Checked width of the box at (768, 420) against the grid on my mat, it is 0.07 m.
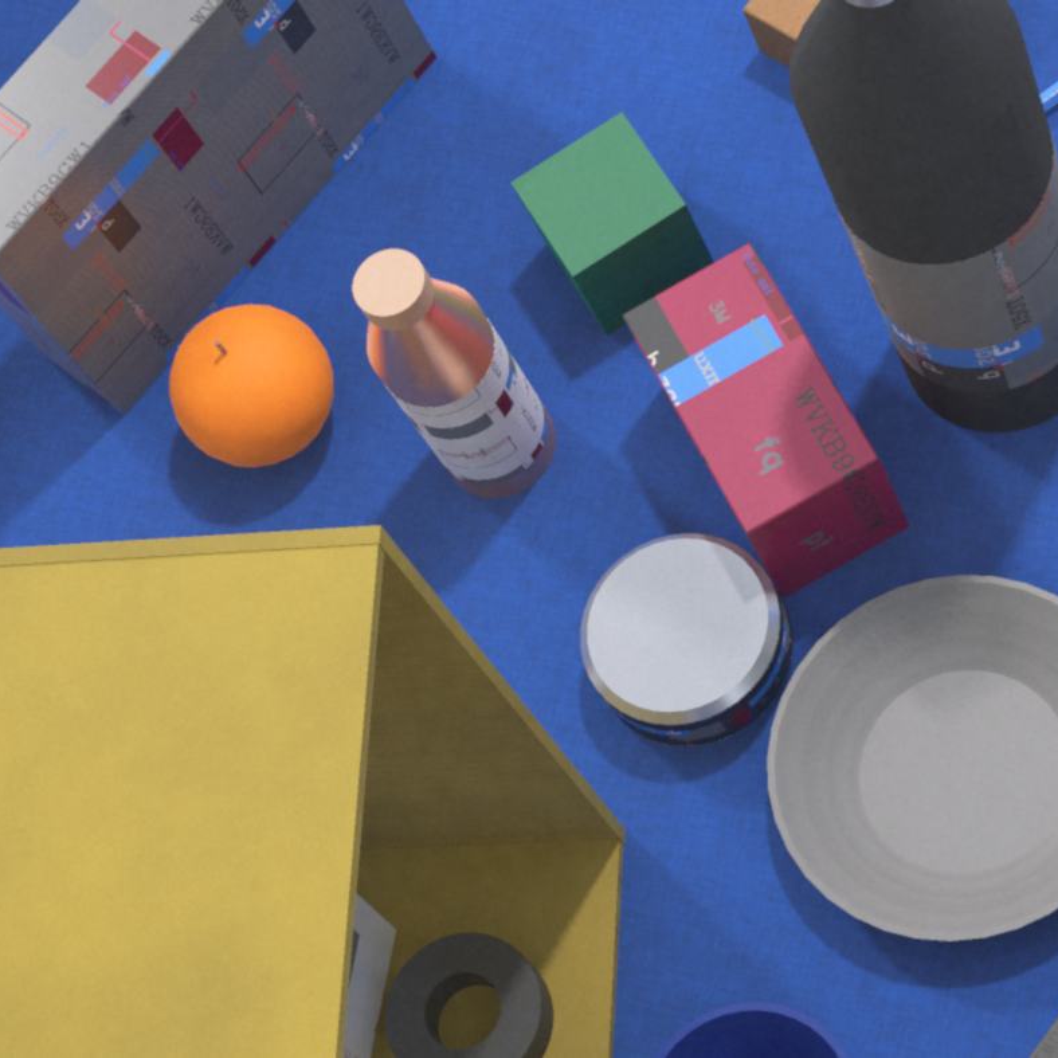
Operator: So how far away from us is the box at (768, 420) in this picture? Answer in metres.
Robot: about 1.61 m
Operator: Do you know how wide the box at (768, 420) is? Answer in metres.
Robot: 0.07 m
